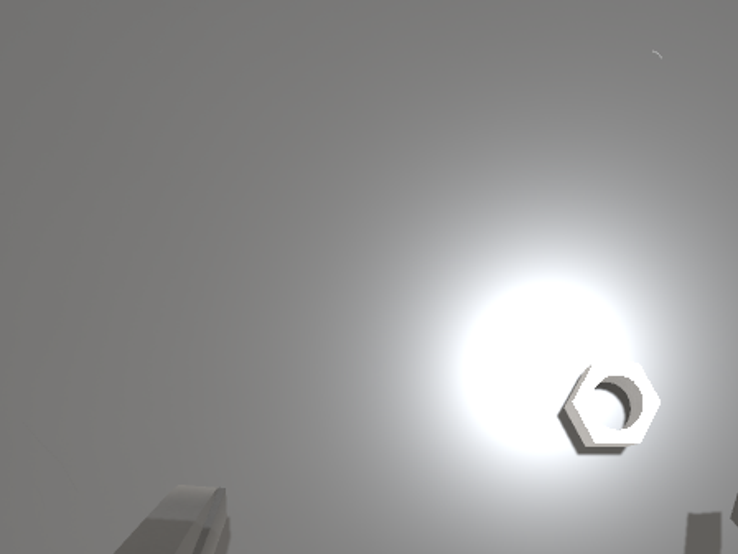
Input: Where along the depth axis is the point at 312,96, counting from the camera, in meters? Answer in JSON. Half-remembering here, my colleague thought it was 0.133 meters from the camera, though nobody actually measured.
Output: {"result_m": 0.16}
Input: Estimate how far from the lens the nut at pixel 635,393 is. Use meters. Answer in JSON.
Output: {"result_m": 0.127}
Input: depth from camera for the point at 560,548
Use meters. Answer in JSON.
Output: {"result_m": 0.123}
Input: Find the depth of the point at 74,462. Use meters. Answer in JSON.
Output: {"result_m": 0.136}
